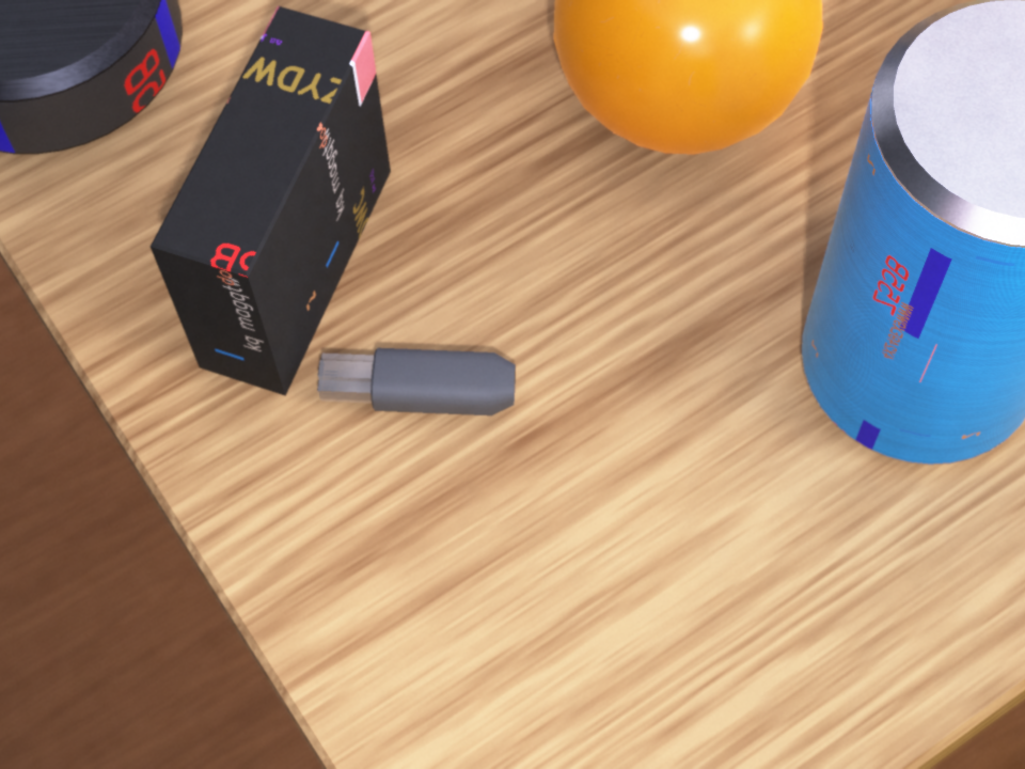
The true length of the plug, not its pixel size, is 5.4 centimetres.
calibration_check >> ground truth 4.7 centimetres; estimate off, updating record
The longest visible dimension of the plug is 4.7 centimetres.
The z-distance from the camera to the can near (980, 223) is 31 centimetres.
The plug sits 40 centimetres from the camera.
